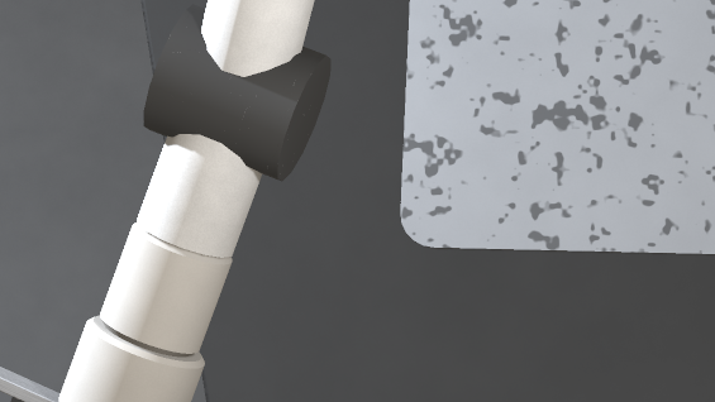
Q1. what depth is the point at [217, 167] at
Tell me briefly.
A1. 9.7 feet.

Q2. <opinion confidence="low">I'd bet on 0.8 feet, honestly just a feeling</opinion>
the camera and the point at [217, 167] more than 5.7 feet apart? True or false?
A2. true

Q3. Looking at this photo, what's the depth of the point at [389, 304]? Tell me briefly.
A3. Depth: 10.5 feet.

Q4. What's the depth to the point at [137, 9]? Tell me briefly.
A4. I'd say 13.9 feet.

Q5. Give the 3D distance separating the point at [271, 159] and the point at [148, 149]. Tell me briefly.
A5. Somewhere around 4.2 feet.

